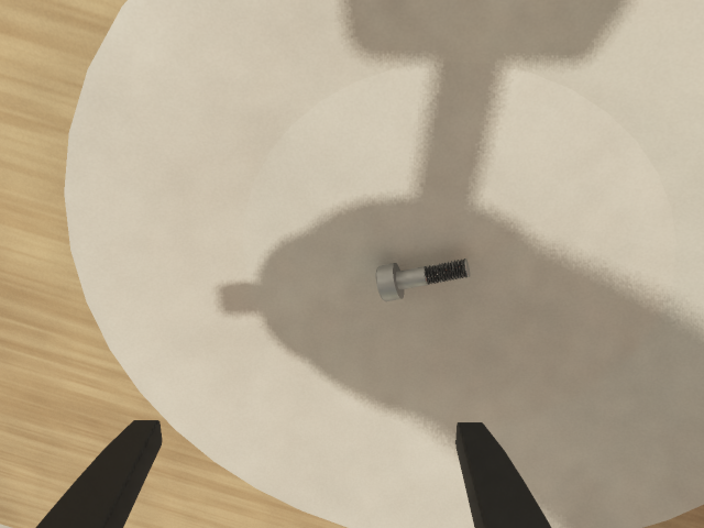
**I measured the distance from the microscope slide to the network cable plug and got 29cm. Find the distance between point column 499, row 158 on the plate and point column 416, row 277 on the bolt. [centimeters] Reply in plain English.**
4.3cm

